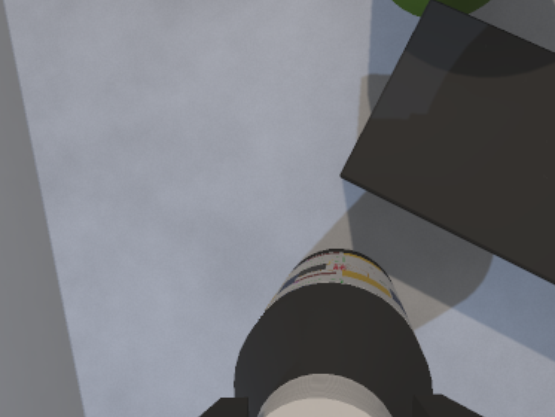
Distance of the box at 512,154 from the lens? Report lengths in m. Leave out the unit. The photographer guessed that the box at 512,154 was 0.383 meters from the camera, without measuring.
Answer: 0.173
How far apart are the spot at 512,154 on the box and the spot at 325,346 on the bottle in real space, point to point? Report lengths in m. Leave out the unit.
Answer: 0.092
